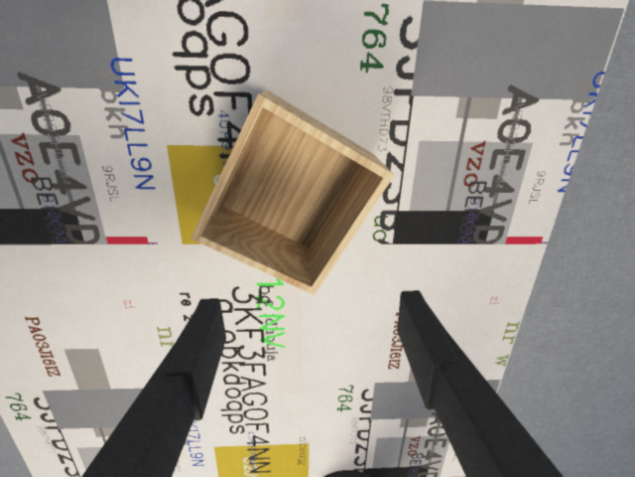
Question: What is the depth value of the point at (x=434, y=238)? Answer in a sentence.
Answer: The point at (x=434, y=238) is at a depth of 12.5 inches.

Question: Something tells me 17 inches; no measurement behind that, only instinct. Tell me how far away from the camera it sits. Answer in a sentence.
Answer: The camera sees the point at (x=434, y=238) at a depth of 12.5 inches.

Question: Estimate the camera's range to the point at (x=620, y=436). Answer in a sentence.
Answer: The z-distance from the camera to the point at (x=620, y=436) is 74.4 inches.

